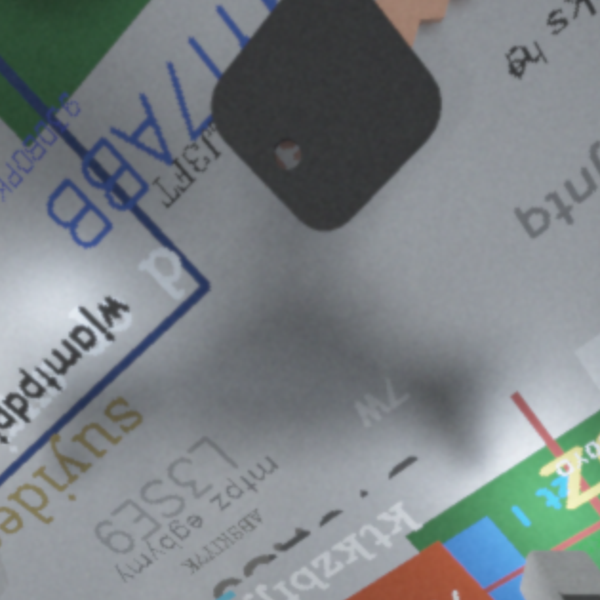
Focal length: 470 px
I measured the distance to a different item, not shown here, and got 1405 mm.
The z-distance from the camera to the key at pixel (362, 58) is 71 mm.
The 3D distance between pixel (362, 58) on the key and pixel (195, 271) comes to 39 mm.
